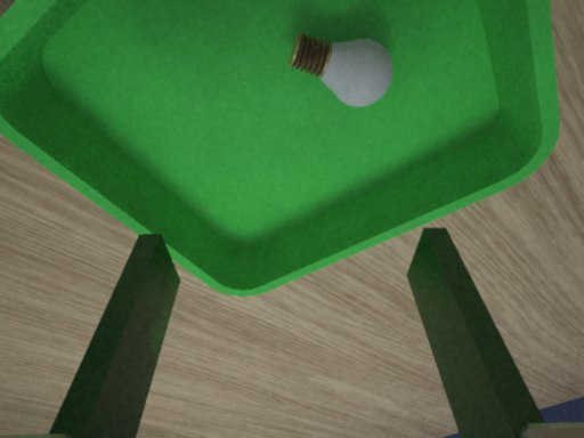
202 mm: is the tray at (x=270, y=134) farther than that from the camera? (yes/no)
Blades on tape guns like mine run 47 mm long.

no

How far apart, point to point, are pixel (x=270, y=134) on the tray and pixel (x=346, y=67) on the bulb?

55 mm

